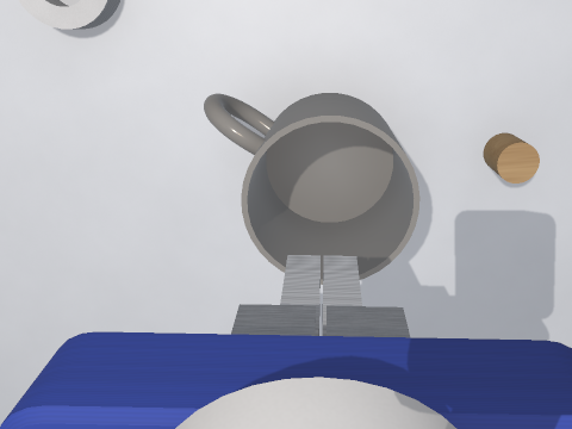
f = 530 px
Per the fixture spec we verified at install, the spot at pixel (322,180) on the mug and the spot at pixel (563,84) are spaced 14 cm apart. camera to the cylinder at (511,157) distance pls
The camera sees the cylinder at (511,157) at a depth of 26.3 cm.

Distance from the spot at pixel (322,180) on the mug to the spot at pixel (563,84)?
The direct distance between the spot at pixel (322,180) on the mug and the spot at pixel (563,84) works out to 14 cm.

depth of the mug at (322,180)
The camera depth at the mug at (322,180) is 29.8 cm.

